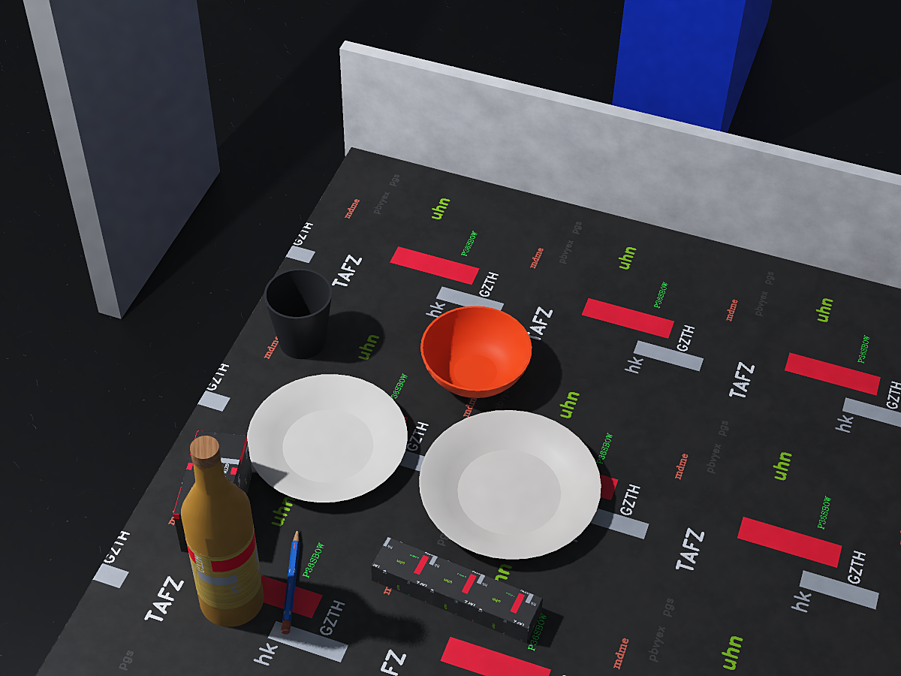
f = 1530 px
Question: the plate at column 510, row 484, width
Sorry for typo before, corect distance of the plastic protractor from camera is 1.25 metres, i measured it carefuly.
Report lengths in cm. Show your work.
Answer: Depth ≈ 190.5 cm
Opposite edges: (420, 474), (600, 494)
Size in pixels = √((600 − 420)² + (494 − 474)²) = 181 px
True size = depth × size in pixels ÷ focal length = 190.5 × 181 ÷ 1530 = 22.5 cm
